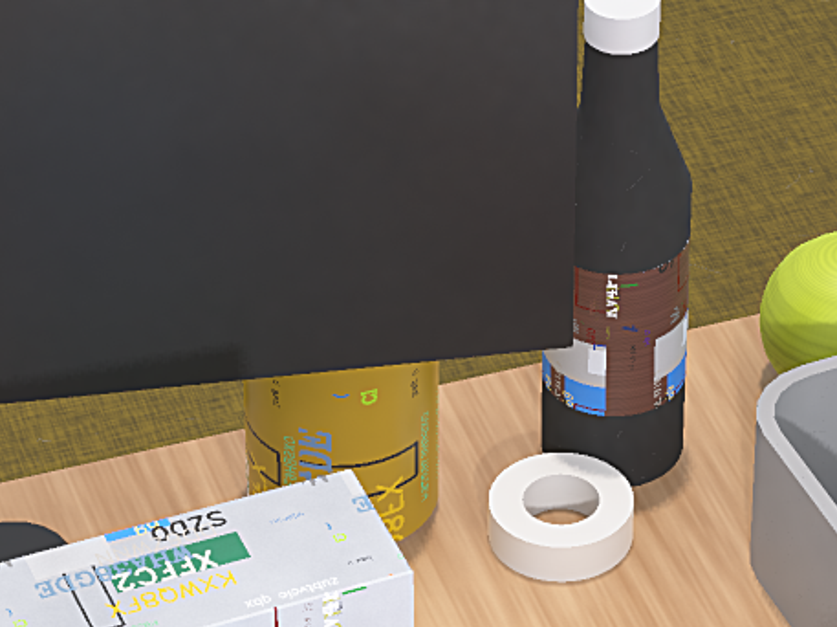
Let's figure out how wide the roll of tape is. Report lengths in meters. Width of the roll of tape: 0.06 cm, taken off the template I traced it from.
0.06 cm can't be right. It looks like about 0.06 m.

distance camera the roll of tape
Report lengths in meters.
about 2.19 m

